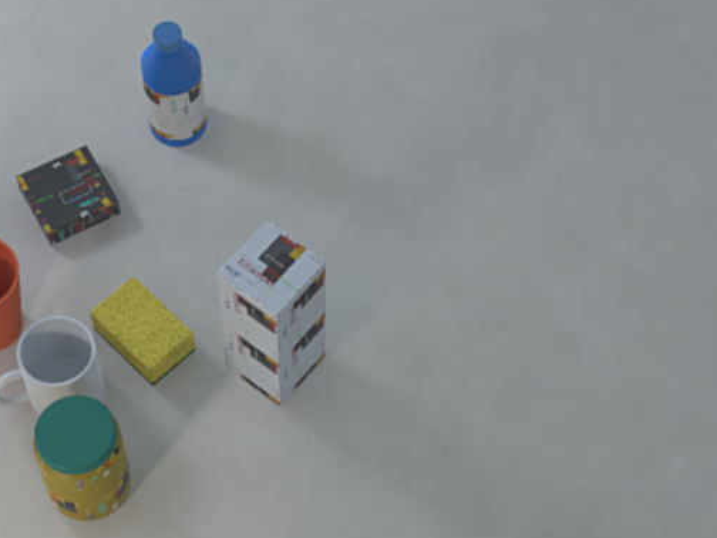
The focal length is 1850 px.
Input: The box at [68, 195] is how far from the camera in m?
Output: 1.94
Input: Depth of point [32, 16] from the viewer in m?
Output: 2.09
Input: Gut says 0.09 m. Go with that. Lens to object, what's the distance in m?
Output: 2.09
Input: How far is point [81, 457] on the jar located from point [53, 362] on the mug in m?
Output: 0.21
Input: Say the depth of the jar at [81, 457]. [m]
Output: 1.7
